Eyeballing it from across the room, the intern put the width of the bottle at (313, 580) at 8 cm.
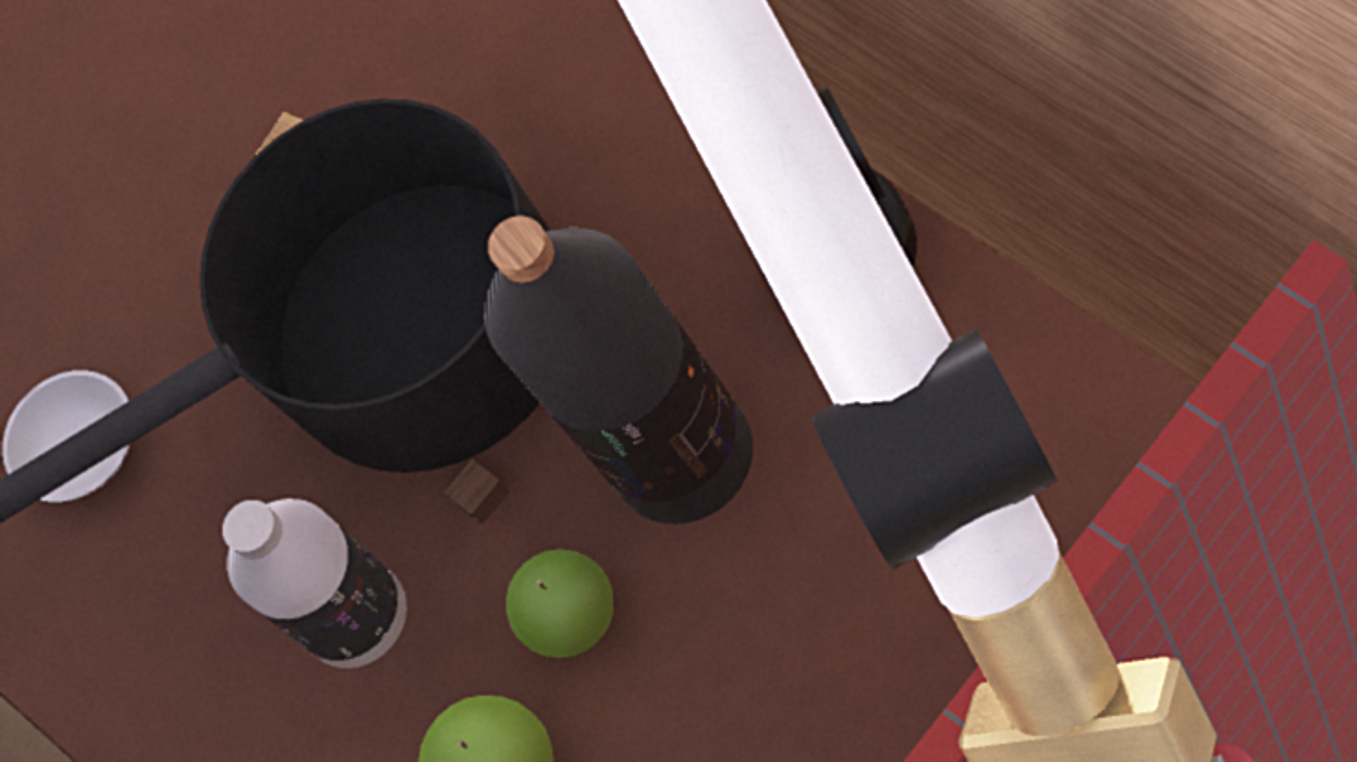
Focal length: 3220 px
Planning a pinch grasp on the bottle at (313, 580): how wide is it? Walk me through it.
Distance from the camera ≈ 181.8 cm
Opposite edges: (273, 620), (349, 535)
Span in the image = sqrt((349 - 273)^2 + (620 - 535)^2) = 114 px
Real span = distance from the camera * span in the image / focal length = 181.8 * 114 / 3220 = 6.4 cm
